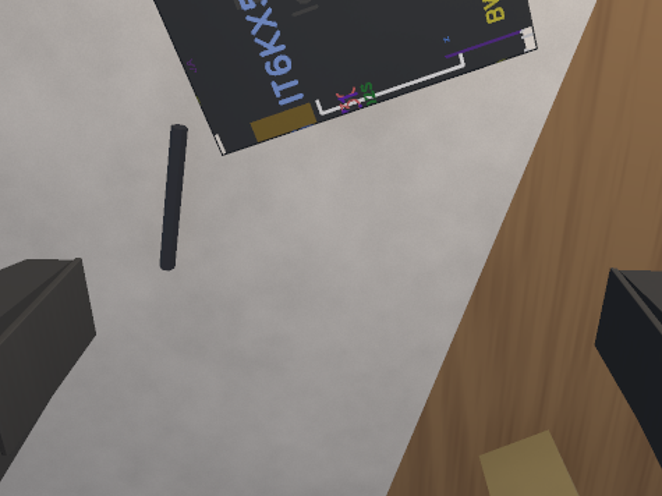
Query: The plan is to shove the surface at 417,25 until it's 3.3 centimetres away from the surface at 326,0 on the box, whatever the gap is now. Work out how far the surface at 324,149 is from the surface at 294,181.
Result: 2.1 centimetres.
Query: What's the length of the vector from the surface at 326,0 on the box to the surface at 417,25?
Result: 2.9 centimetres.
